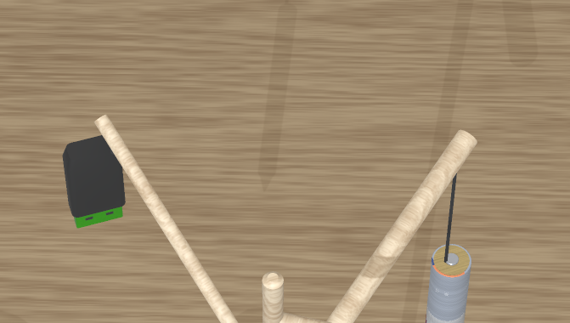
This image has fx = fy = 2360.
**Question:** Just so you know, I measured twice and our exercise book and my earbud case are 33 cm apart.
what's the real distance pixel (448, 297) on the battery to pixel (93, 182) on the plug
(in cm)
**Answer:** 19.5

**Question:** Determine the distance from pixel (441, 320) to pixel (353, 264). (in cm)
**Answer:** 109.9

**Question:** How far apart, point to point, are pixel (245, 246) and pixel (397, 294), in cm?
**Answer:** 15.1

